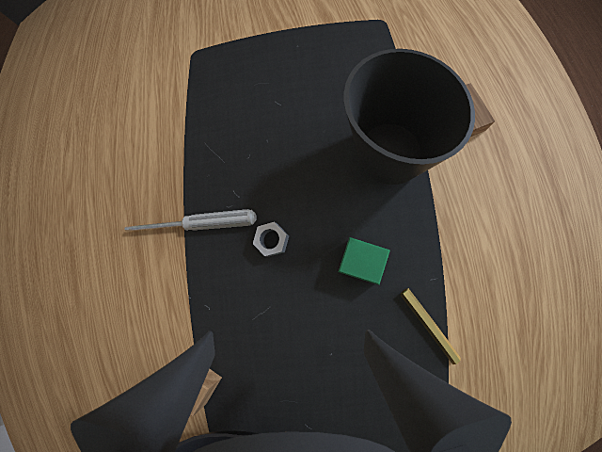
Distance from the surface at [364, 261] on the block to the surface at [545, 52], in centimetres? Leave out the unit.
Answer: 36.1
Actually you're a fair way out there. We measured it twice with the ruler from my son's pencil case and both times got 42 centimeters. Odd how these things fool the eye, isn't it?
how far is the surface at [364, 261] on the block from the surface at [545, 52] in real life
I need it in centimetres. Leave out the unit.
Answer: 42
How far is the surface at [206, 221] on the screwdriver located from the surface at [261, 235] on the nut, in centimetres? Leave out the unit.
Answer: 6.1
